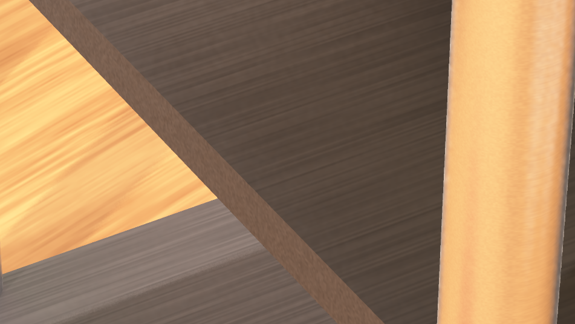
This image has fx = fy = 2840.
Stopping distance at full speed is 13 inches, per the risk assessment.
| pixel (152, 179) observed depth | 32 inches |
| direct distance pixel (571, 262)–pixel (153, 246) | 9.3 inches |
